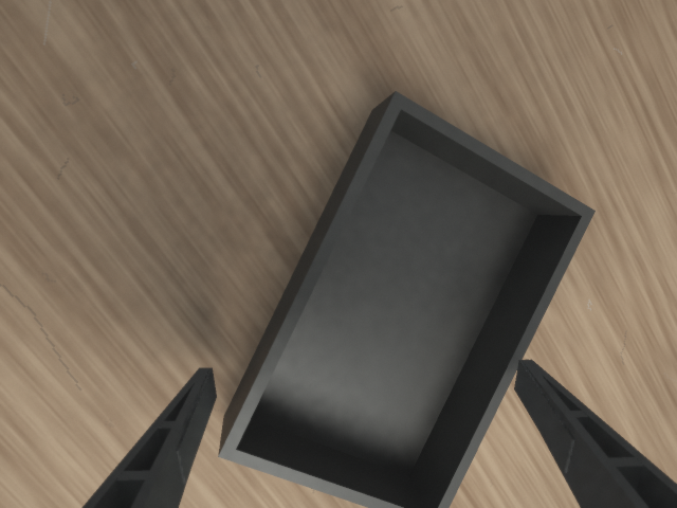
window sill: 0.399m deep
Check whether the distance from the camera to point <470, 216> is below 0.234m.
Yep
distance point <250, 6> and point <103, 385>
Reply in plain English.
Around 0.147m.
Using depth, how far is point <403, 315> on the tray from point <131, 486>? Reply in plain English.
Estimated: 0.108m.
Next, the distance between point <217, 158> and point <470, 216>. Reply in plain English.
Close to 0.101m.
